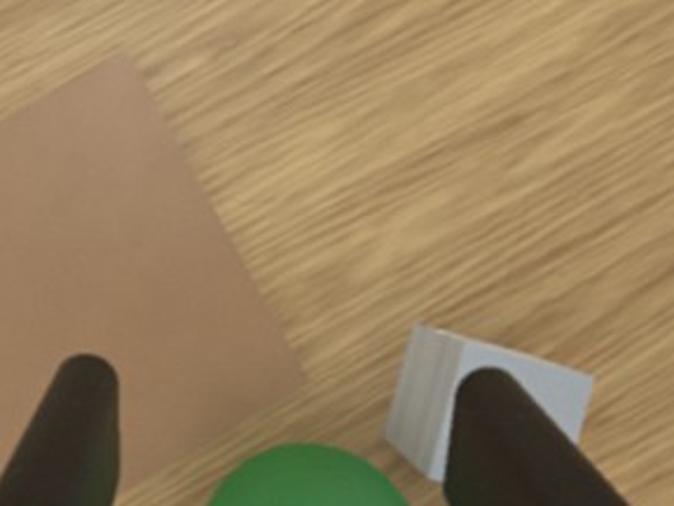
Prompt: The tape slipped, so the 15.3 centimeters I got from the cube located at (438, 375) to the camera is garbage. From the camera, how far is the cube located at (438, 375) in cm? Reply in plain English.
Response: It's roughly 18 centimeters from the lens.

